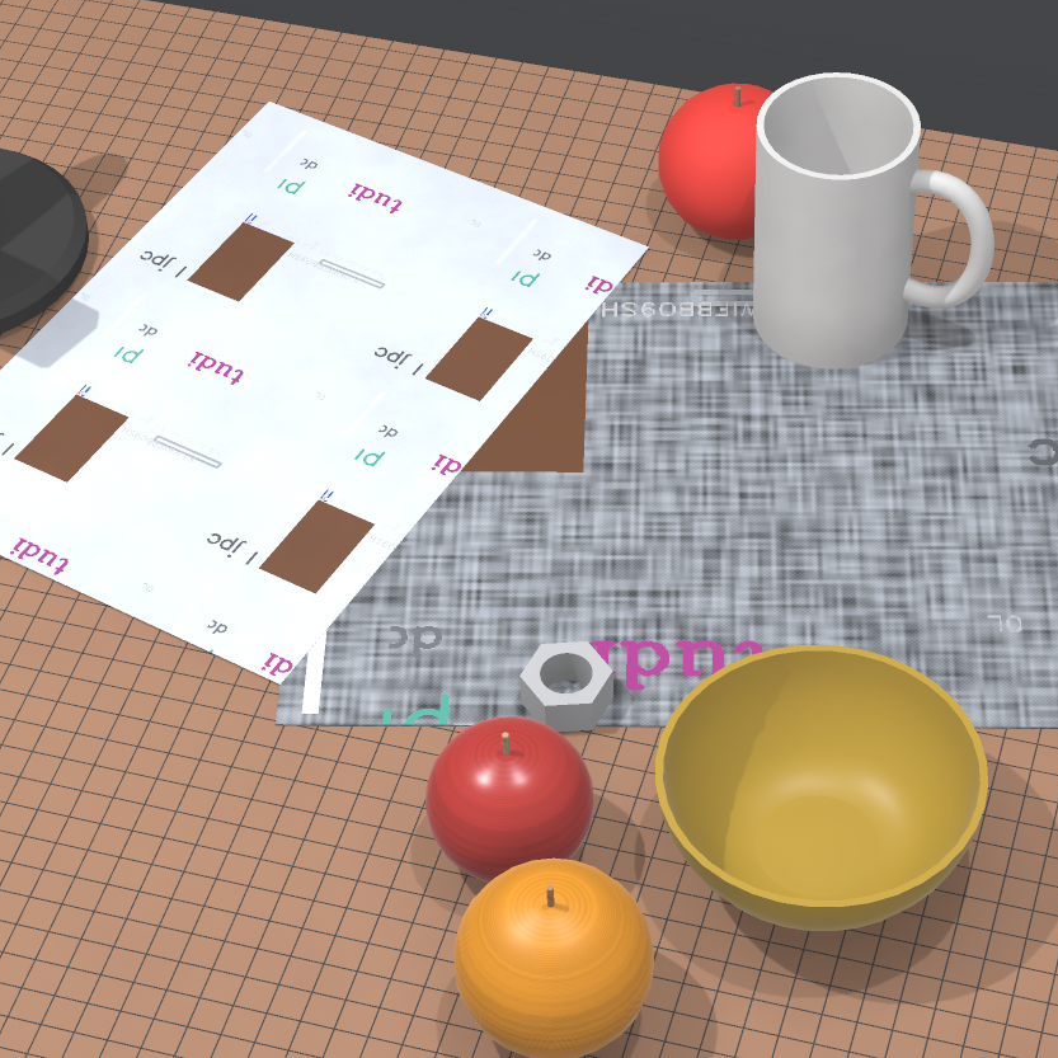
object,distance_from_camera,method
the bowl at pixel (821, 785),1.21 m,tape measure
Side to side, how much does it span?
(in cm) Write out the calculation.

Distance from the camera = 121.0 cm (from the question)
Edges: (657, 788), (987, 788)
Apparent span = 987 - 657 = 330 px
Focal length: about 3250 px
Real span = distance from the camera * apparent span / focal length = 121.0 * 330 / 3250 = 12.3 cm
